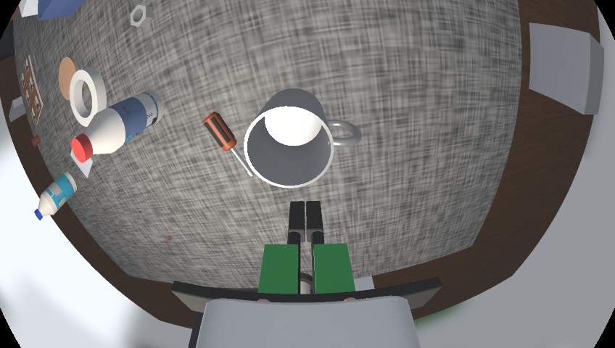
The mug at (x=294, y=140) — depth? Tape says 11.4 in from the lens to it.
11.4 in.
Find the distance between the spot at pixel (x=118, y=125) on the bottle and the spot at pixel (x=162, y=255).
18.2 in.
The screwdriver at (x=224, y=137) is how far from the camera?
10.4 in.
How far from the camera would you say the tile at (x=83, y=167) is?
11.9 in.
